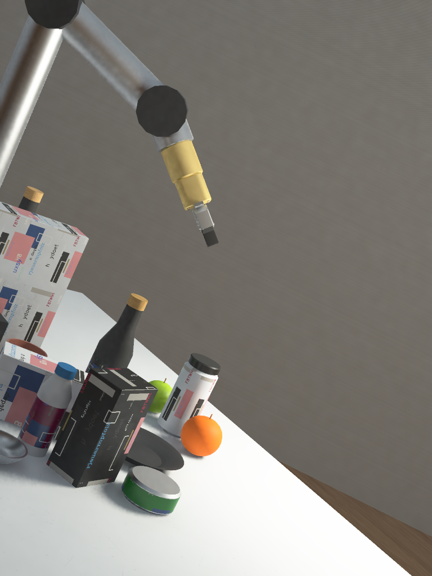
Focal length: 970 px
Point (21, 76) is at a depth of 1.7 meters.
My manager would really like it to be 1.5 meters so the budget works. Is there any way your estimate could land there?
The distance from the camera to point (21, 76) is 1.7 meters.
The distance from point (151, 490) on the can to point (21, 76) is 0.8 meters.
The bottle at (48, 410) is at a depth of 1.4 meters.
